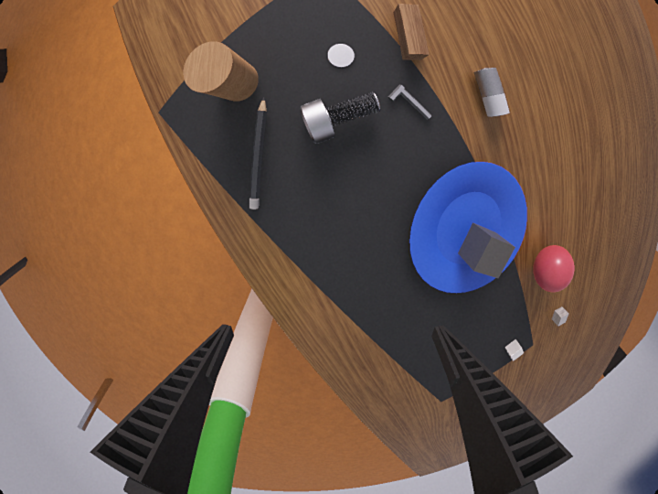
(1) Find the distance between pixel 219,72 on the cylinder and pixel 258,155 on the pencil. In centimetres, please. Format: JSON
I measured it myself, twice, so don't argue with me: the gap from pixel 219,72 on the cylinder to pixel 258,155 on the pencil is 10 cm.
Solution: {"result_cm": 10}
